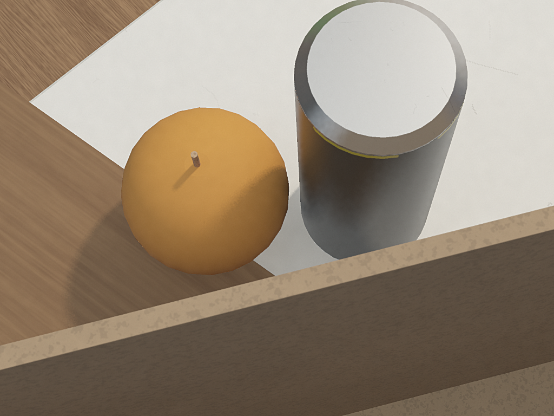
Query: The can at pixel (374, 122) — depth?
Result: 0.314 meters.
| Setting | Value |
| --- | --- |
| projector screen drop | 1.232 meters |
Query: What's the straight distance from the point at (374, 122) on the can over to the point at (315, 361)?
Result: 0.075 meters.
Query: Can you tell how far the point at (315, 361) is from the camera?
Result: 0.286 meters.
